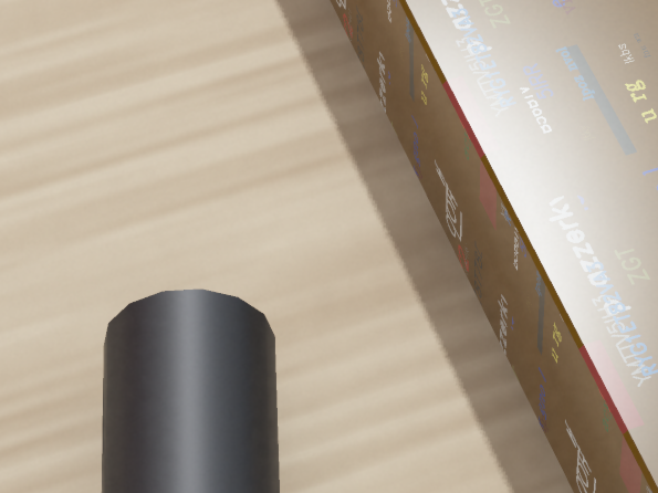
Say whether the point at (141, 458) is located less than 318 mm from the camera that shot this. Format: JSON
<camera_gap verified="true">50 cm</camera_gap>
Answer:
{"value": false}
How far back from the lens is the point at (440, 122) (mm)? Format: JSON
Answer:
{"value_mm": 541}
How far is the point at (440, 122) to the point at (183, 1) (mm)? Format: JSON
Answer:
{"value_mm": 83}
